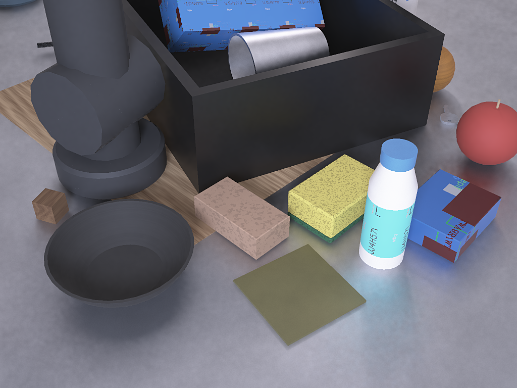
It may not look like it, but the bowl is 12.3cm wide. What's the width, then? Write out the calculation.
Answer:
True size = 12.3 cm (given)
There's nothing to calculate: the width is 12.3 cm.
